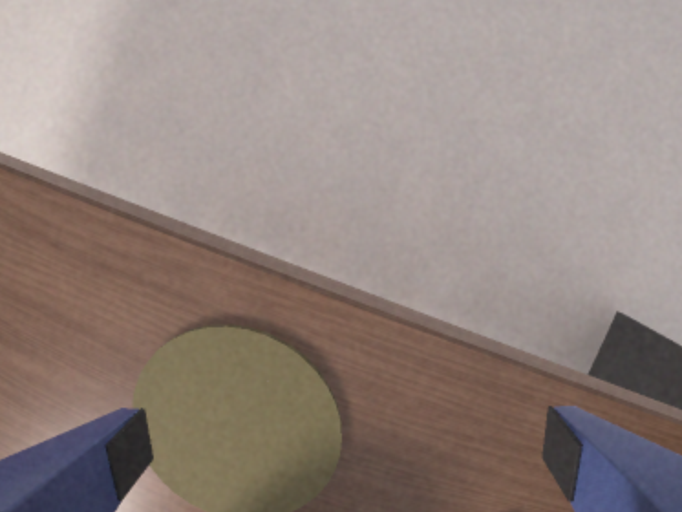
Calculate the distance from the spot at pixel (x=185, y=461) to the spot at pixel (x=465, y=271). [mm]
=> Approx. 695 mm.
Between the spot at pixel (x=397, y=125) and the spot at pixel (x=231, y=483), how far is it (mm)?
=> Approx. 699 mm.
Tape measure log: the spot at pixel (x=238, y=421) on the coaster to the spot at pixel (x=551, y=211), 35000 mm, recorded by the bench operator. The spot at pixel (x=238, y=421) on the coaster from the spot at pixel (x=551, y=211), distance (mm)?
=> 35000 mm can't be right. It looks like about 749 mm.
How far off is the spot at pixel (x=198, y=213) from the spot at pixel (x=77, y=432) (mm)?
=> Approx. 792 mm.
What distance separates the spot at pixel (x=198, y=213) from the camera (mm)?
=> Approx. 864 mm.
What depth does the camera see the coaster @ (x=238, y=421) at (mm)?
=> Approx. 217 mm.
